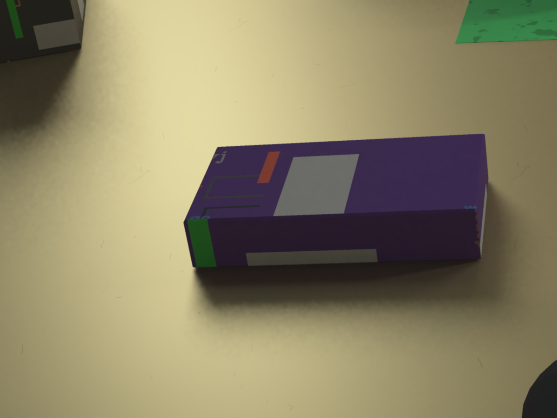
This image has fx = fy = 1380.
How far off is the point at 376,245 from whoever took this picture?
~48 centimeters.
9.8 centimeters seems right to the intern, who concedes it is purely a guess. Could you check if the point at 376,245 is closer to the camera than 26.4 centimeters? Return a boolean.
False
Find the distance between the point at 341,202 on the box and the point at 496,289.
~6.3 centimeters.
